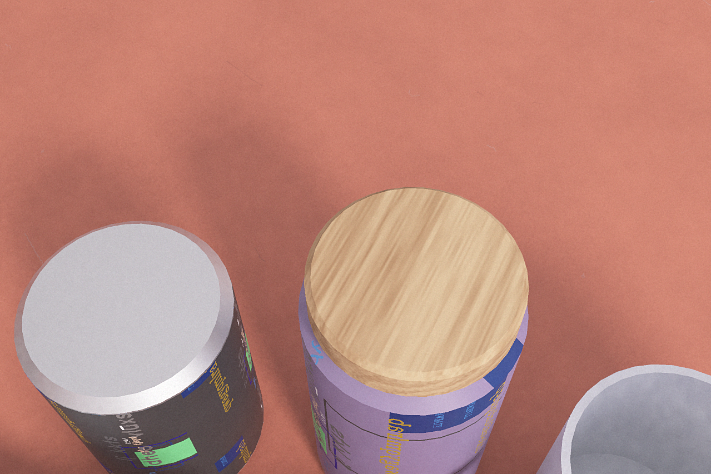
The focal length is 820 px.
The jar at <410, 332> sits 0.231 m from the camera.
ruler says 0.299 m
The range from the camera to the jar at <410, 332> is 0.299 m.
